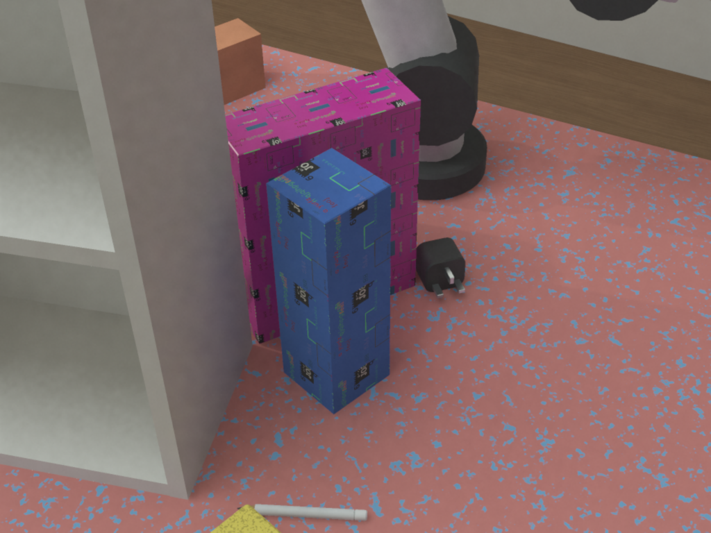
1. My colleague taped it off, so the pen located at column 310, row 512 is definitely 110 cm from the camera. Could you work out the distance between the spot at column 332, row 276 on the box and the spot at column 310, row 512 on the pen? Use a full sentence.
The Euclidean distance from the spot at column 332, row 276 on the box to the spot at column 310, row 512 on the pen measures 25.3 cm.
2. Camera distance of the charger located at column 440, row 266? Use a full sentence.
The charger located at column 440, row 266 has a depth from the camera of 133.5 cm.
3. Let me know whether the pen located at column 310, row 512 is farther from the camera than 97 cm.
Yes.
